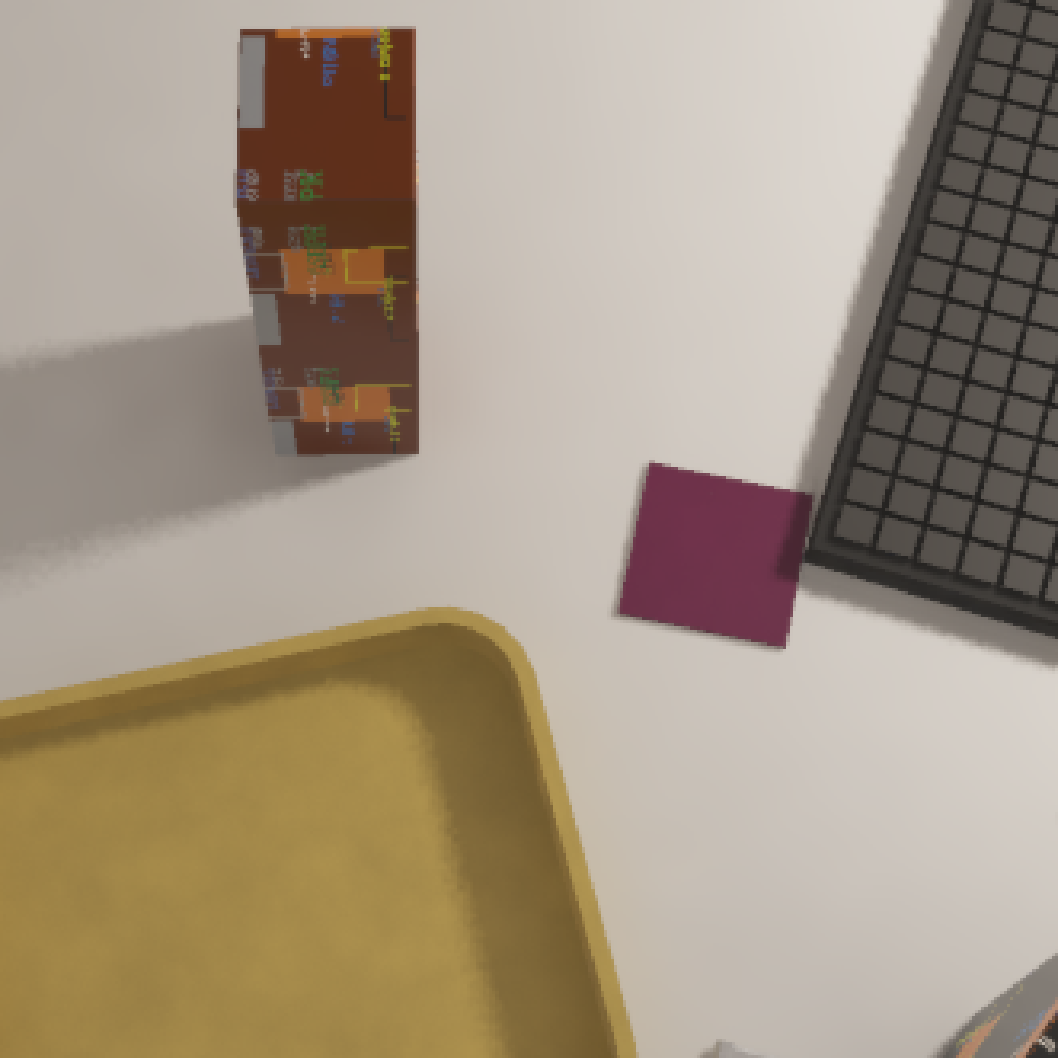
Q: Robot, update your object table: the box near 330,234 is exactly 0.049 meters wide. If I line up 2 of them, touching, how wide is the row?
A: 0.098 meters
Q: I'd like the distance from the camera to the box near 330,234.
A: 0.555 meters
